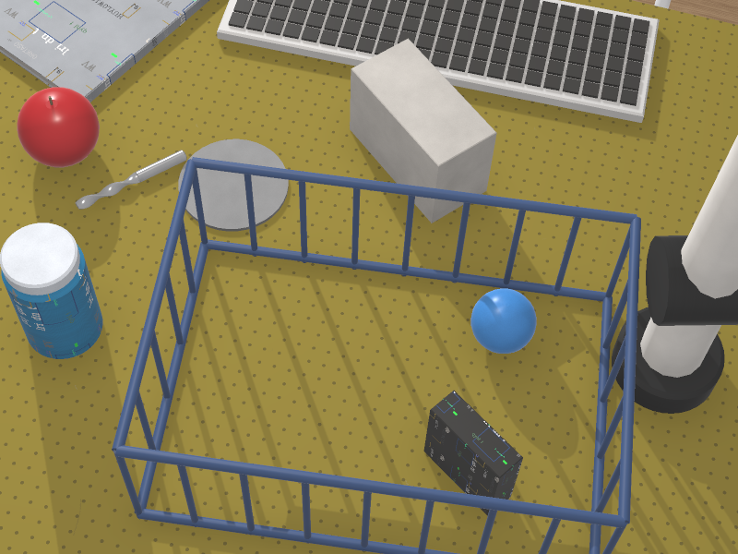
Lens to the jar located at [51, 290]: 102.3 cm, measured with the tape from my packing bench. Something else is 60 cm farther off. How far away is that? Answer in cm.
162.3 cm
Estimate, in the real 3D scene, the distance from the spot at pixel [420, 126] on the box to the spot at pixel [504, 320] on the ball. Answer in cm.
About 19 cm
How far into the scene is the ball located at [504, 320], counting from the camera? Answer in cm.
About 108.9 cm
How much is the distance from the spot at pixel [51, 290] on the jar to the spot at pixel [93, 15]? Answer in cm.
About 39.3 cm
